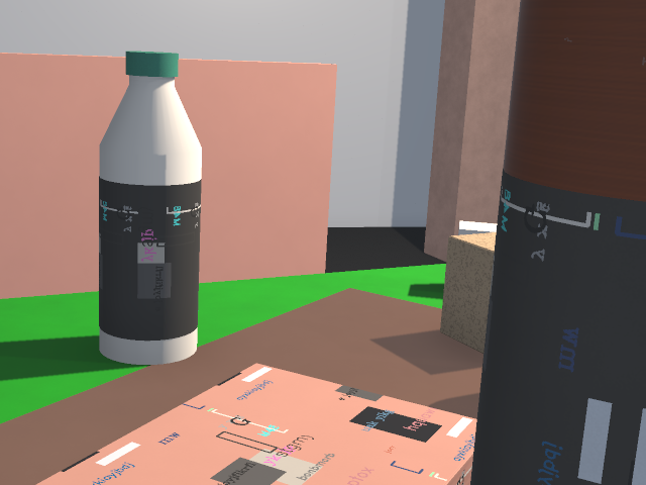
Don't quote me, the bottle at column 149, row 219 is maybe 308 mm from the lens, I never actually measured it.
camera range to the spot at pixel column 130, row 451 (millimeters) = 366
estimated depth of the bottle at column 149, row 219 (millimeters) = 504
